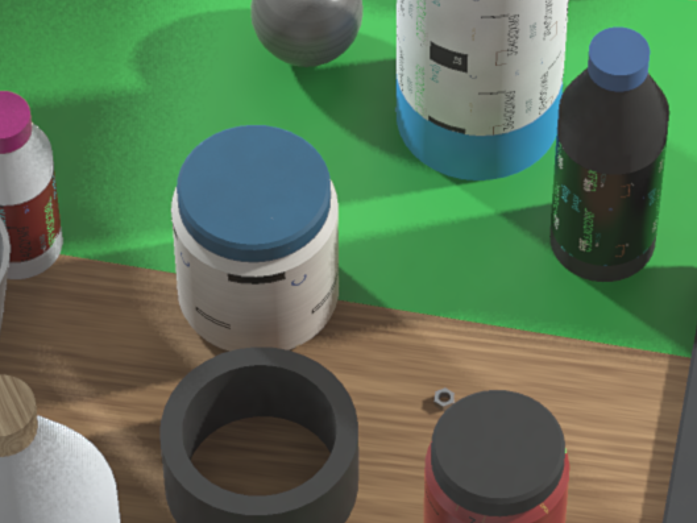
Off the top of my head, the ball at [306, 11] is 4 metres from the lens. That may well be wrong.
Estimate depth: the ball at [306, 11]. roughly 1.96 metres
